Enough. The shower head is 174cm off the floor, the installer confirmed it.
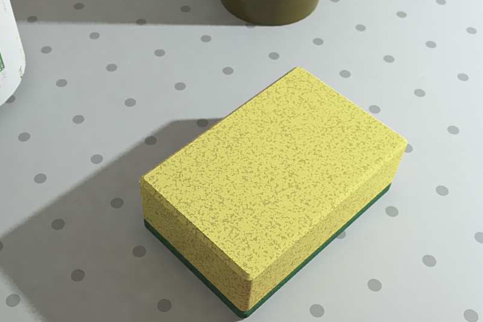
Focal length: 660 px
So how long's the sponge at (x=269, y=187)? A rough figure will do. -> around 11cm
